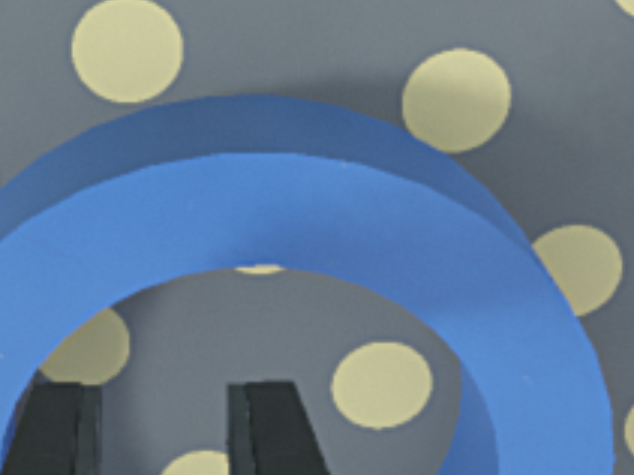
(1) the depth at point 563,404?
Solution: The z-distance from the camera to point 563,404 is 19.3 cm.
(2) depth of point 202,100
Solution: The range from the camera to point 202,100 is 18.9 cm.
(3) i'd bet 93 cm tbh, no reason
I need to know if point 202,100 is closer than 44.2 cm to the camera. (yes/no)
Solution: Yes
